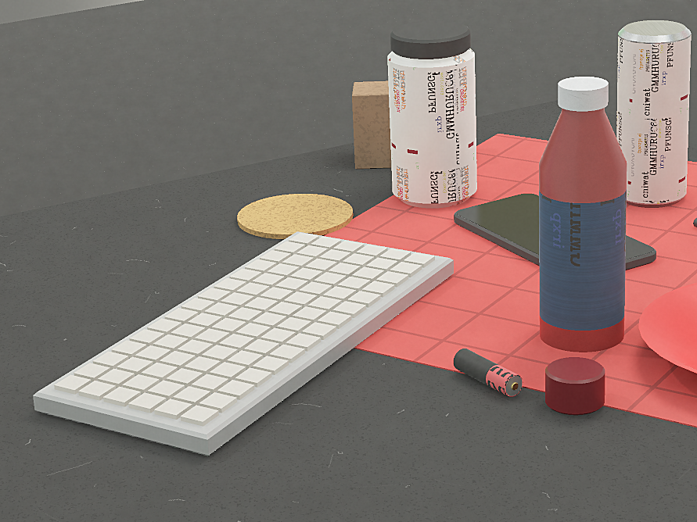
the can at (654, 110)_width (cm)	5
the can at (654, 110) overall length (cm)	14
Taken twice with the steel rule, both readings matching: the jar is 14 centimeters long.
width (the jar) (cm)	6
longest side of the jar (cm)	14
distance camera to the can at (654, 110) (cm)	130
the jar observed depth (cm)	133
